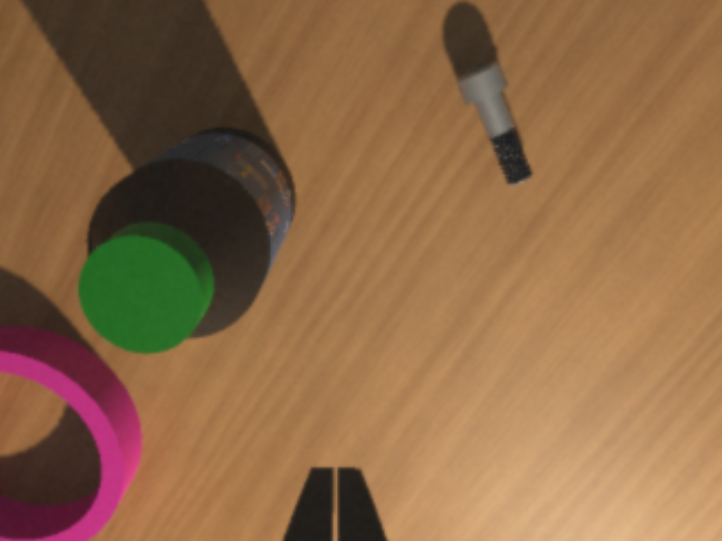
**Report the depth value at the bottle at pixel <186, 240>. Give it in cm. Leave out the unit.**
19.3

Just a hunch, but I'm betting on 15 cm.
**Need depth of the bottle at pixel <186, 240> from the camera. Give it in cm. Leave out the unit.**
19.3

